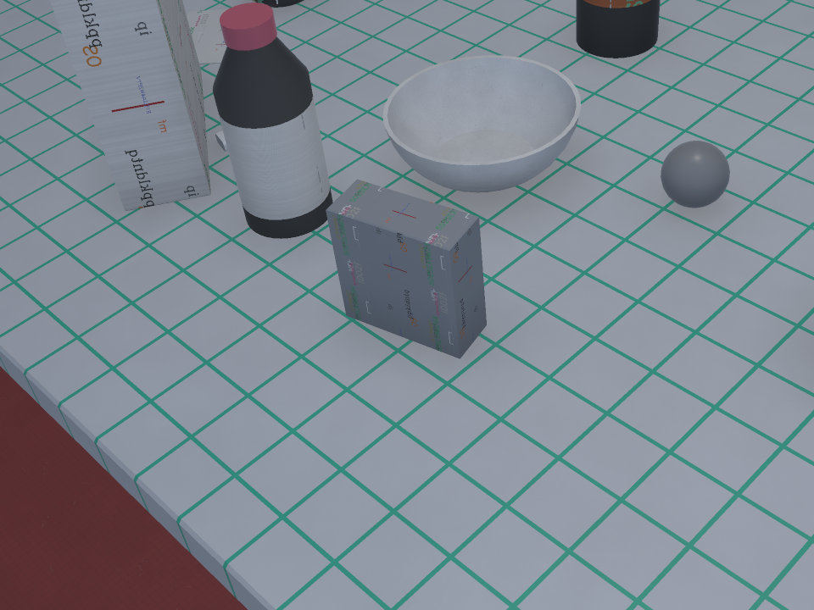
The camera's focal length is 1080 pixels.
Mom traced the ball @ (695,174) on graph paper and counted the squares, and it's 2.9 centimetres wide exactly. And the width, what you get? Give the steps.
Physical span ≈ 2.9 cm, as given
No estimate is needed, so the answer is 2.9 cm.
